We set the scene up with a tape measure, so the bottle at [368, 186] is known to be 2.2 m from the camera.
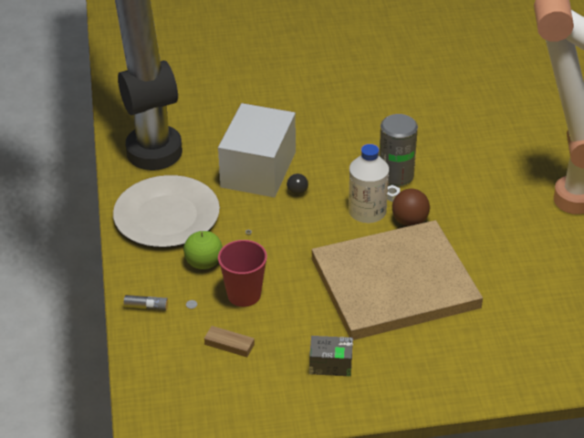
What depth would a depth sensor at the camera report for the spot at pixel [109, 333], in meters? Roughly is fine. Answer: Approximately 2.1 m
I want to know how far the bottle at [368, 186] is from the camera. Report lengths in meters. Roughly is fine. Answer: 2.2 m
